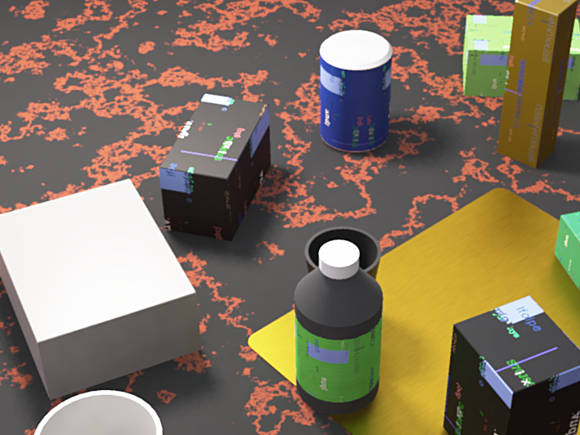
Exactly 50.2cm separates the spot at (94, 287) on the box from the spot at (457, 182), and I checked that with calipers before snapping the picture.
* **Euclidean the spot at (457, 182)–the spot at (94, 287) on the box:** 50.2cm
